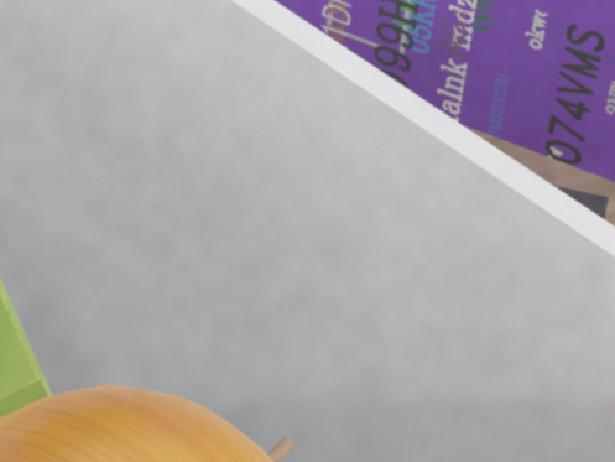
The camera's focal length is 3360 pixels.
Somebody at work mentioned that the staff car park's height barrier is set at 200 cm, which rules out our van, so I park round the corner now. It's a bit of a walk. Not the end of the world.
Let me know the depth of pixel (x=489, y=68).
80 cm
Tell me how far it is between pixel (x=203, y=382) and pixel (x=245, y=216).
6 cm
